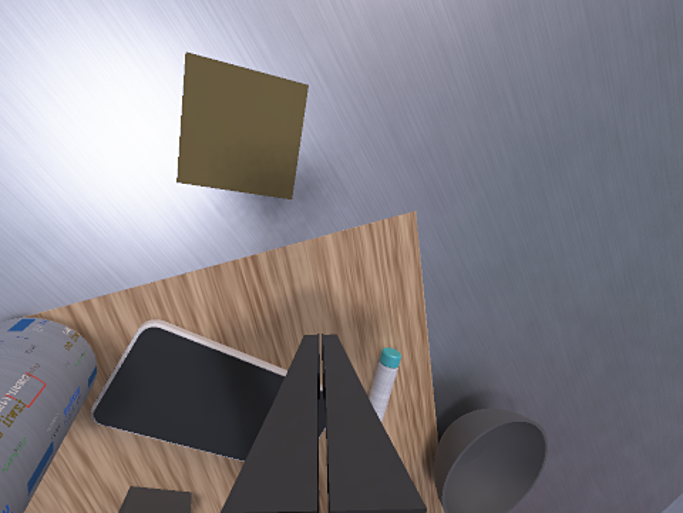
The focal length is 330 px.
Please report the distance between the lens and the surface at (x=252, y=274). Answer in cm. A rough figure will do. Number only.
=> 22
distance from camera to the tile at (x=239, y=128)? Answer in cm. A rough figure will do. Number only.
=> 19
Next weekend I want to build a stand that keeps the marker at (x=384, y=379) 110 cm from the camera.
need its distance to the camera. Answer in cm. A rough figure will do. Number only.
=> 26
